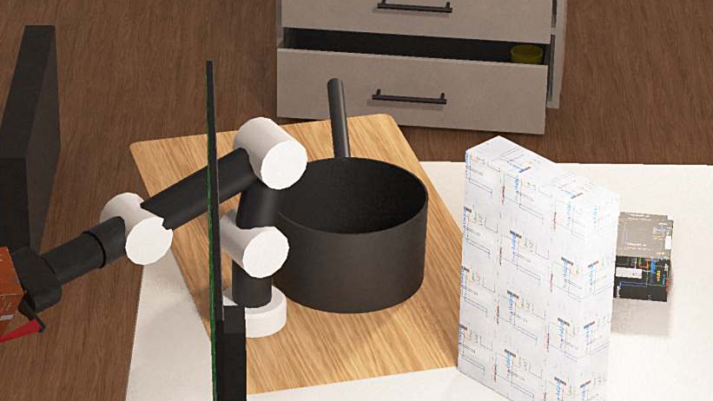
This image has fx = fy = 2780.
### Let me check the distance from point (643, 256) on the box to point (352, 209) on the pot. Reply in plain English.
Straight-line distance, point (643, 256) on the box to point (352, 209) on the pot: 39 centimetres.

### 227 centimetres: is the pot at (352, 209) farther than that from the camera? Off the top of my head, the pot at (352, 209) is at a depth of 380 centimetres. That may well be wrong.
Yes.

